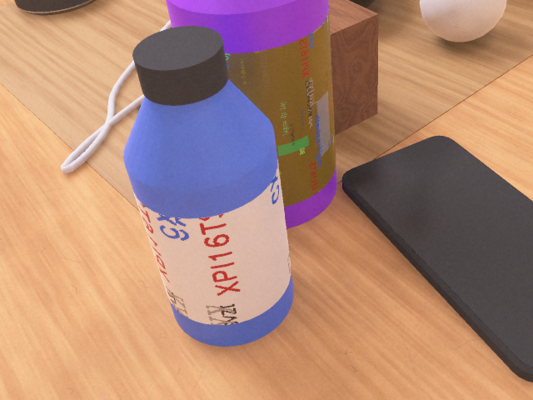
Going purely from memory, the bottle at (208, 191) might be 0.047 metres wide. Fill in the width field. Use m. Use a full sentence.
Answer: Edge to edge, the bottle at (208, 191) spans 0.054 metres.
